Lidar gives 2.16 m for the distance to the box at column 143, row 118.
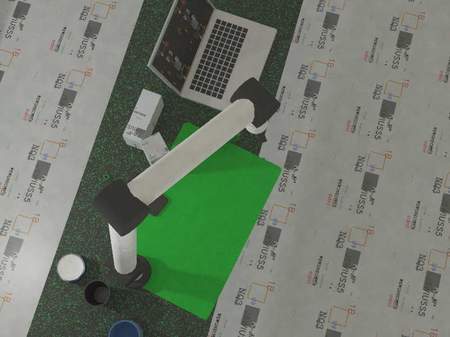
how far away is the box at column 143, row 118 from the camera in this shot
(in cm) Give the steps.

Distance from the camera ≈ 216.0 cm (given)
There's nothing to calculate: the depth is 216.0 cm.
